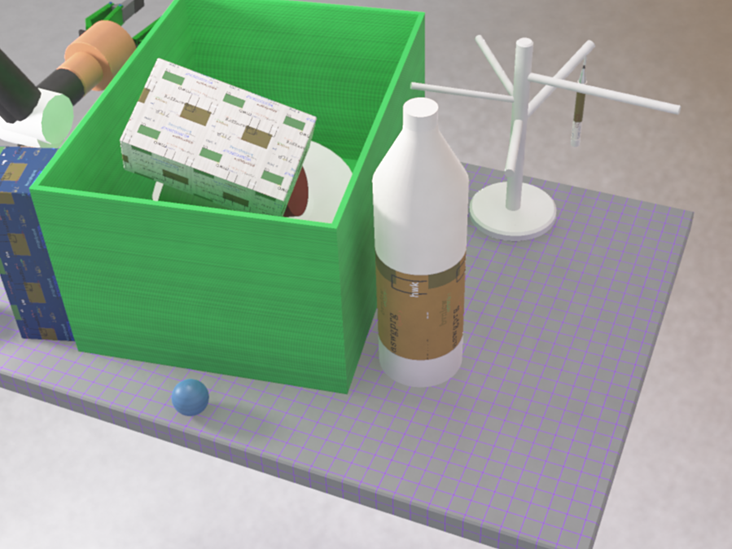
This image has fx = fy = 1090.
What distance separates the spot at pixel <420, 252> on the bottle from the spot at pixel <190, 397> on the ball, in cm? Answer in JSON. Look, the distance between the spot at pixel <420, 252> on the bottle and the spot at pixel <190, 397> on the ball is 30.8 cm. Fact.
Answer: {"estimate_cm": 30.8}
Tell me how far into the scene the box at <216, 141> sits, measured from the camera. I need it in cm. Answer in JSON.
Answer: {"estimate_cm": 114.5}
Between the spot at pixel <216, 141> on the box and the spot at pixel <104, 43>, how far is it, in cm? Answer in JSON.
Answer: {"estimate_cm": 46.4}
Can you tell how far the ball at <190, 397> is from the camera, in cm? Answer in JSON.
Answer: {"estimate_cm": 119.4}
